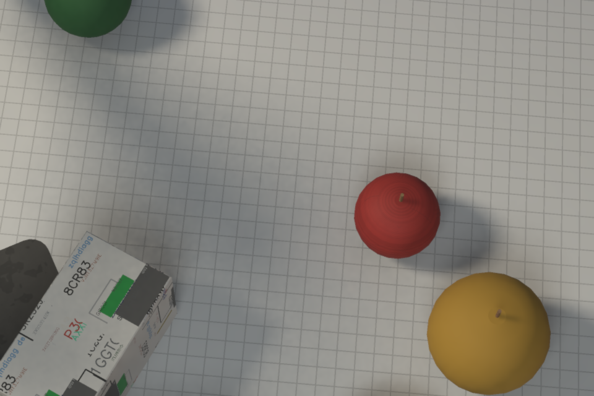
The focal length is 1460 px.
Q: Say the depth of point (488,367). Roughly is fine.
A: 97 centimetres.
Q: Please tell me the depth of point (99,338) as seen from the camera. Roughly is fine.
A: 95 centimetres.
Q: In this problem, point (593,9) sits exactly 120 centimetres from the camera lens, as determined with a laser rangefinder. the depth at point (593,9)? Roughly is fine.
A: 120 centimetres.
